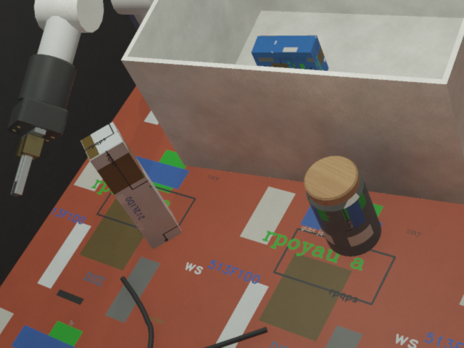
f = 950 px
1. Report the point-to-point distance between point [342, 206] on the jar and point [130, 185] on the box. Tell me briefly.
Roughly 263mm in a straight line.
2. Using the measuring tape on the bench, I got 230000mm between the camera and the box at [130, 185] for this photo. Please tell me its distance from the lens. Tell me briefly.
230000mm can't be right. It looks like about 1167mm.
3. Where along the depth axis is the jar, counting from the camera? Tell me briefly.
It's roughly 1059mm from the lens.
